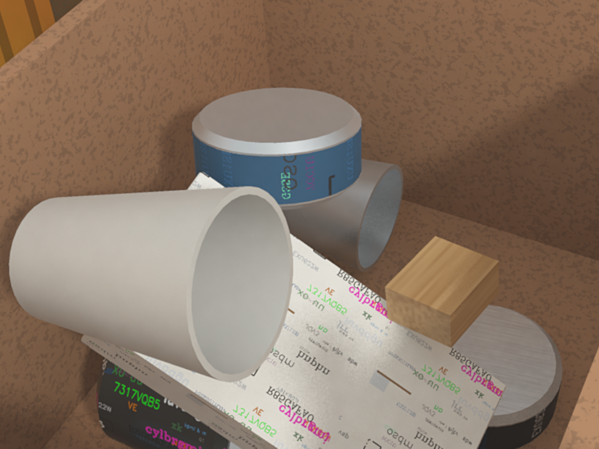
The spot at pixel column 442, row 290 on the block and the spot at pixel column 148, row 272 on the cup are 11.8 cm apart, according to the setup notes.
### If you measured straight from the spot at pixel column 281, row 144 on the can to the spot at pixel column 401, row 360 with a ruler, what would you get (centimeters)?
8.9

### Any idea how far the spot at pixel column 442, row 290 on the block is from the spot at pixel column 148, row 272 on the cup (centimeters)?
11.8

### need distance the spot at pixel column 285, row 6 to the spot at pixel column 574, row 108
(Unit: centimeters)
14.6

